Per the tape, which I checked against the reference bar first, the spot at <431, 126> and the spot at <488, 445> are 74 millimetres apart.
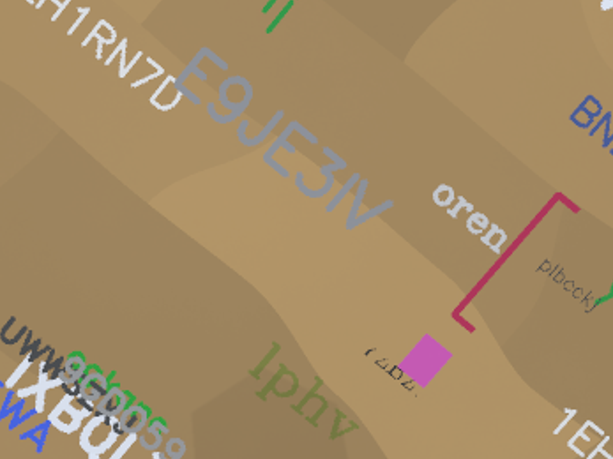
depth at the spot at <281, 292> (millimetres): 200
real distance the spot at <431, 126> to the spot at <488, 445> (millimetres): 74
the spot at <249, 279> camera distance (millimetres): 199
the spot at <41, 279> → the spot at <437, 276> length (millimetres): 90
